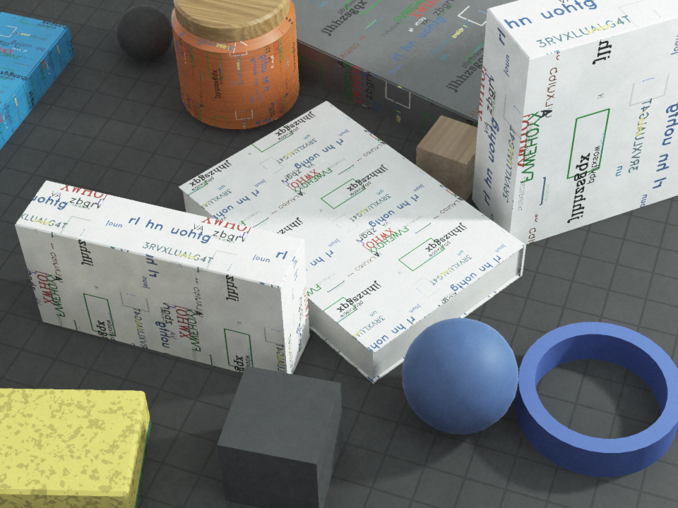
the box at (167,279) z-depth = 74.1 cm
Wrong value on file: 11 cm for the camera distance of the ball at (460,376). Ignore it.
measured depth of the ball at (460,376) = 70.6 cm
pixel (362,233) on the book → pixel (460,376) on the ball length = 15.1 cm
